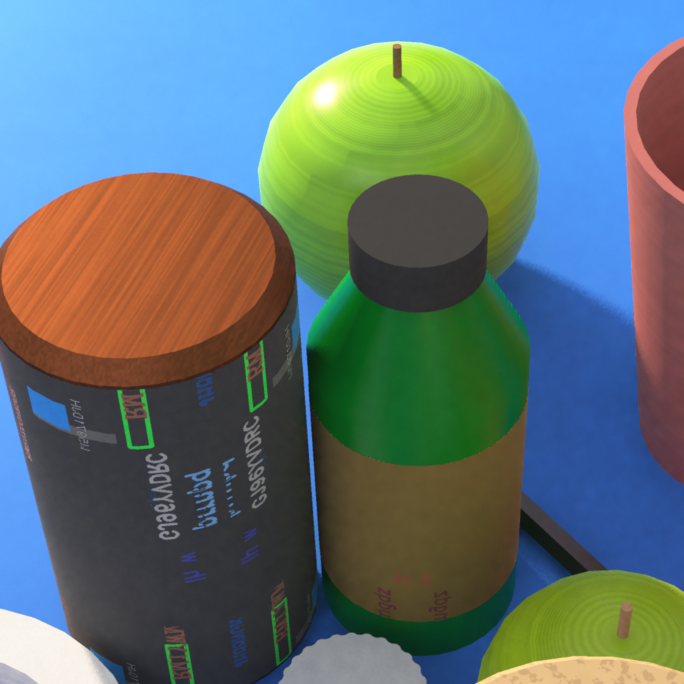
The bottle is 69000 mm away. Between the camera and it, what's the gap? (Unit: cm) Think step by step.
69000 mm can't be right, so I'll go by the picture.
Real span ≈ 5.0 cm
Endpoints: (310, 415), (526, 415)
Span in the image = 526 - 310 = 216 px
Focal length ≈ 1700 px
Depth = focal length * real span / span in the image = 1700 * 5.0 / 216 = 39.4 cm
